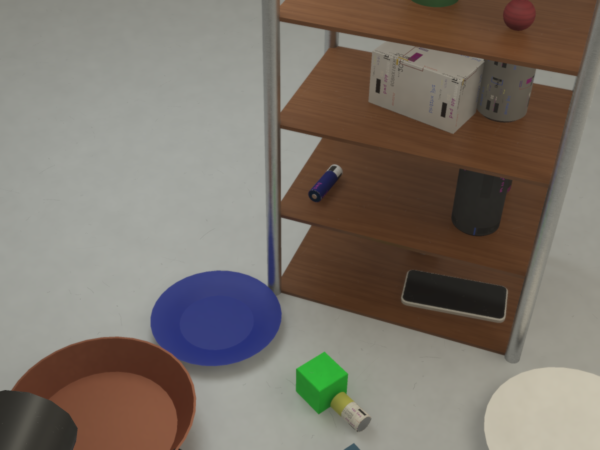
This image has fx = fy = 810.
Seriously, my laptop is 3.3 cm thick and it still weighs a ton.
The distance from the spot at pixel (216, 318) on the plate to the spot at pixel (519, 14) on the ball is 59.2 cm.
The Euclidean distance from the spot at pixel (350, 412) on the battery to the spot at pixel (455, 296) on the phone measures 27.6 cm.
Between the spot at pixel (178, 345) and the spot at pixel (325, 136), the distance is 36.2 cm.
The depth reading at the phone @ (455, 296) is 121.2 cm.
